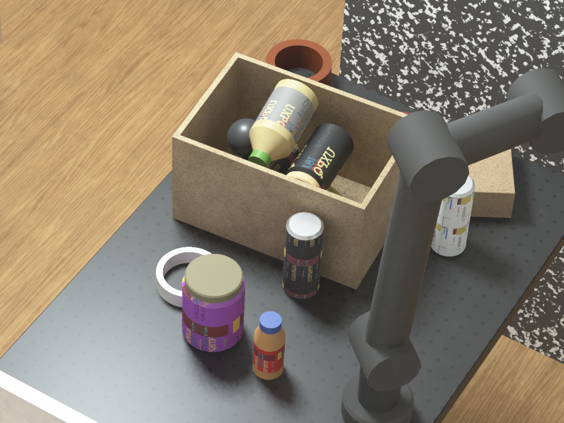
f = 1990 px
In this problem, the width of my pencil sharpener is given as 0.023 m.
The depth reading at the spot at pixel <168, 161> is 4.02 m.
